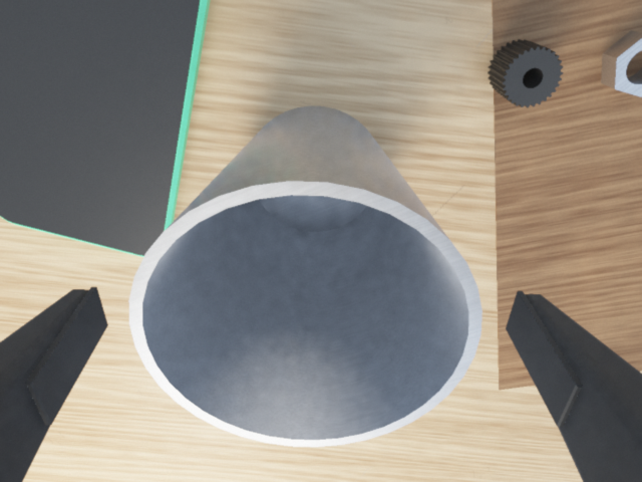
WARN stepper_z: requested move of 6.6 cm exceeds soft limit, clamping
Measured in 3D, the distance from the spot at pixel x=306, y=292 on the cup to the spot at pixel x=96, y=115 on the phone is 10.6 cm.
